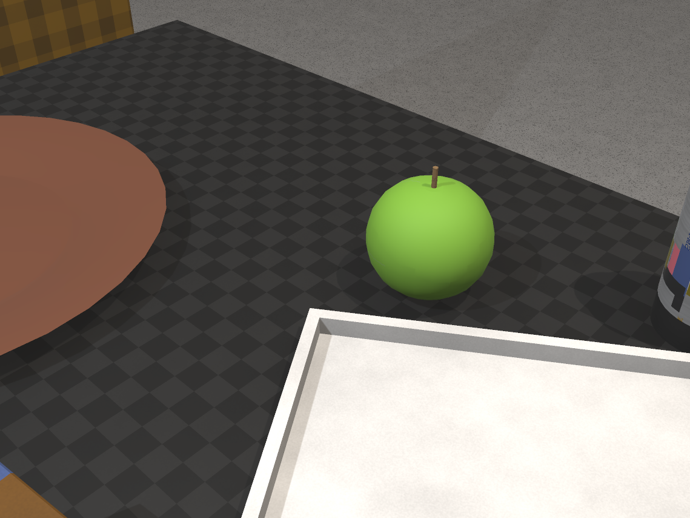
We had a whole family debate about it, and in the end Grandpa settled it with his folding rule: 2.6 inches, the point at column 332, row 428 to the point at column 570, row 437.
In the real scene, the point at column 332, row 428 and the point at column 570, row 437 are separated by 2.6 inches, point to point.
